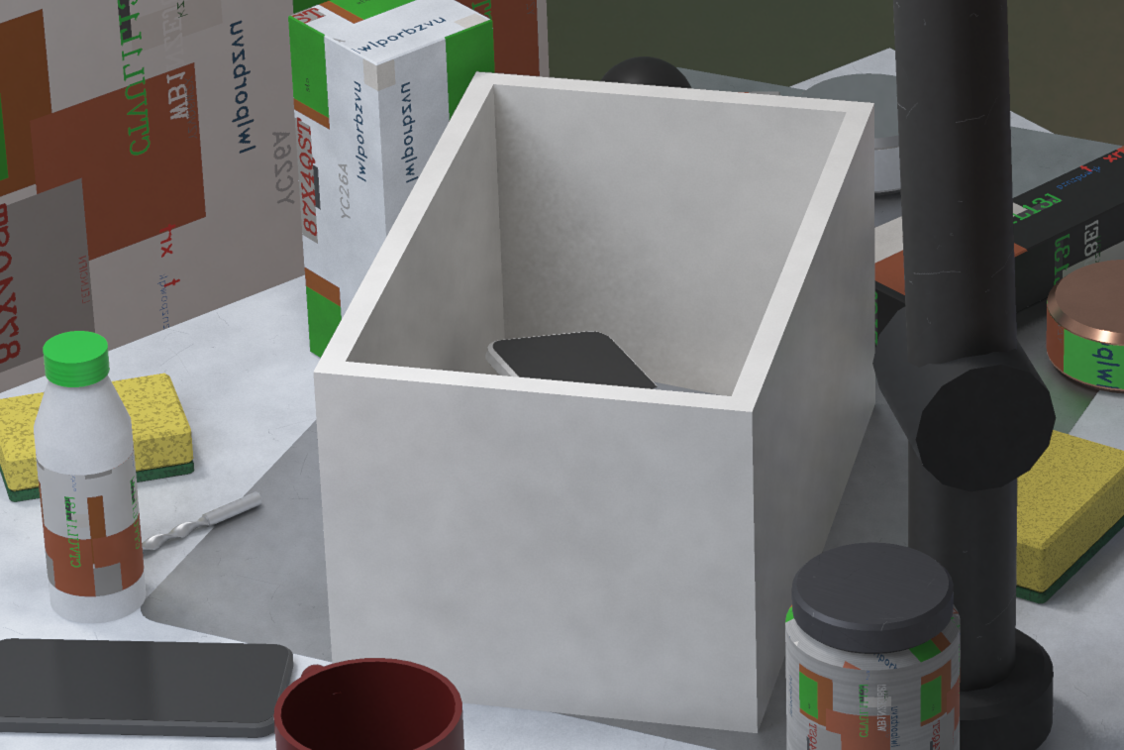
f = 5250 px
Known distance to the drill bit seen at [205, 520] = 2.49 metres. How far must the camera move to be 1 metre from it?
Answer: 1.49 metres
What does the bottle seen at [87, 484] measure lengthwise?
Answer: 0.14 metres
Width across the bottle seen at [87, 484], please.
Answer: 0.04 metres
